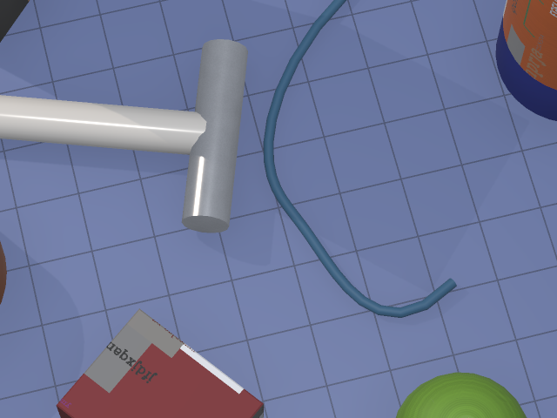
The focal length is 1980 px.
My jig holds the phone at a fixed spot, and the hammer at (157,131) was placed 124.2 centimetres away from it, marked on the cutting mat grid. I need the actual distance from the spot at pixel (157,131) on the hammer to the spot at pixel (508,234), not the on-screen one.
I get 23 centimetres.

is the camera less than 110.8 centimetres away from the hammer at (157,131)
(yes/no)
no

